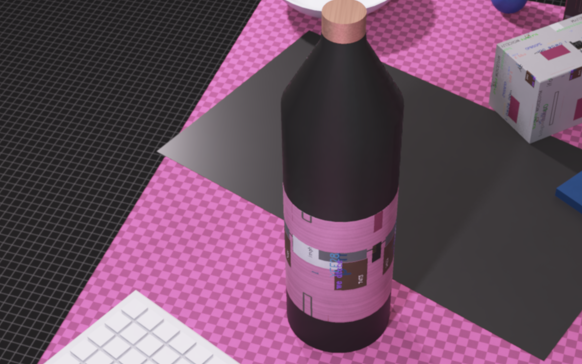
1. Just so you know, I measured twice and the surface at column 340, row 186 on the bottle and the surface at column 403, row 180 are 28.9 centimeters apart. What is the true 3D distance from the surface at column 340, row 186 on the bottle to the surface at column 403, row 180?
28.9 centimeters
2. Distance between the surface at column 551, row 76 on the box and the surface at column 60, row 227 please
145.9 centimeters
